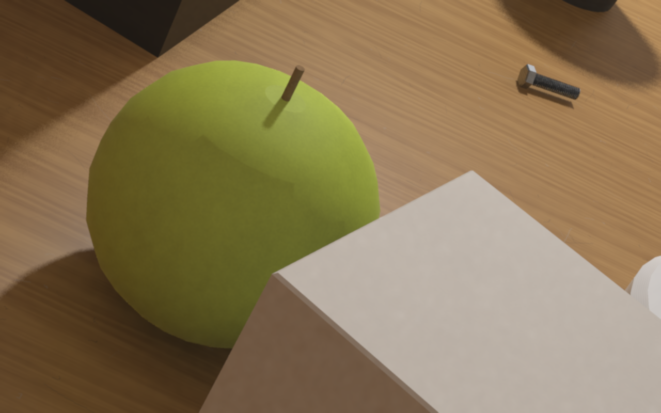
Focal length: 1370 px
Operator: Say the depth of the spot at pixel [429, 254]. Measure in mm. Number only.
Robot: 323
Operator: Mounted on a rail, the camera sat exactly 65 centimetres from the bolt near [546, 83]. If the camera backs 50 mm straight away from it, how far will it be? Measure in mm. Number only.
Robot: 700
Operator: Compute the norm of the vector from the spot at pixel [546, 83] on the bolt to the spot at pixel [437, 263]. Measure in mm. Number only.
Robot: 326
